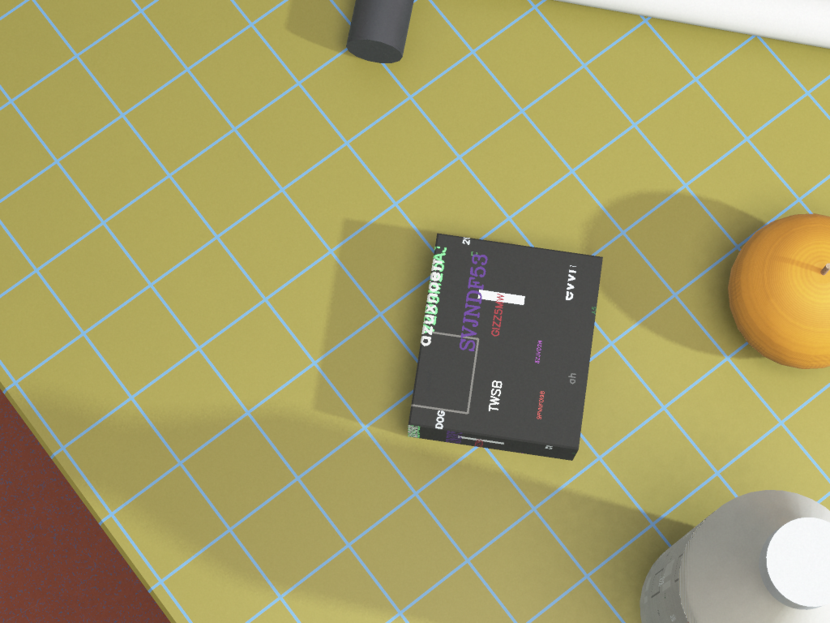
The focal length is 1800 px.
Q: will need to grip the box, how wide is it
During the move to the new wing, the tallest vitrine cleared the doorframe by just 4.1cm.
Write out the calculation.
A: Depth ≈ 79.0 cm
Opposite edges: (422, 335), (589, 359)
Span in pixels = √((589 - 422)² + (359 - 335)²) = 169 px
True span = depth · span in pixels / focal length = 79.0 · 169 / 1800 = 7.4 cm
